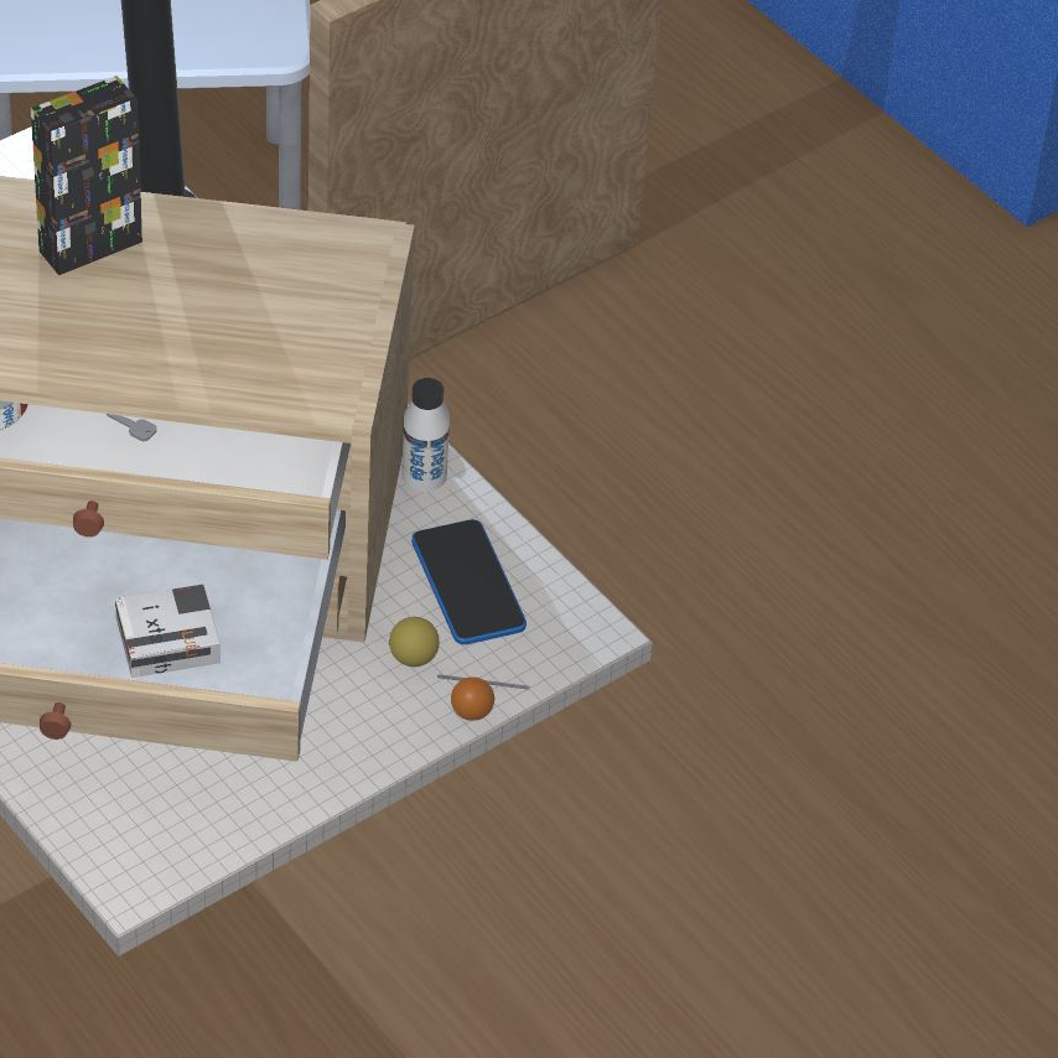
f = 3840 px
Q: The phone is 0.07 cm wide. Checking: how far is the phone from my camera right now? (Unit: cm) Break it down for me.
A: 0.07 cm can't be right, so I'll go by the picture.
Real size ≈ 7.0 cm
Opposite edges: (435, 596), (501, 567)
Apparent size = √((501 − 435)² + (596 − 567)²) = 72 px
Distance from the camera = focal length × real size / apparent size = 3840 × 7.0 / 72 = 373.3 cm
